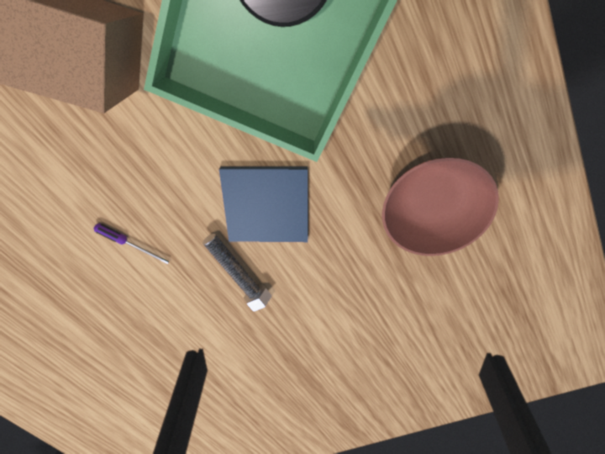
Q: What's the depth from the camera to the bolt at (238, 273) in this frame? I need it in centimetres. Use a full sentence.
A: Seen from the camera, the bolt at (238, 273) lies at a depth of 49.4 cm.
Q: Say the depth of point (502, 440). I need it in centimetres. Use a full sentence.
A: The depth of point (502, 440) is 205.3 cm.
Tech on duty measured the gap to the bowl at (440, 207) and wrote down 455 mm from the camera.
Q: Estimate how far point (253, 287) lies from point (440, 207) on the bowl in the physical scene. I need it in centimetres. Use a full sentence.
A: The segment joining point (440, 207) on the bowl and point (253, 287) has a length of 25.1 cm.
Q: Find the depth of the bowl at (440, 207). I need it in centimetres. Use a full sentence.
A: The camera is separated from the bowl at (440, 207) by 45.5 cm.
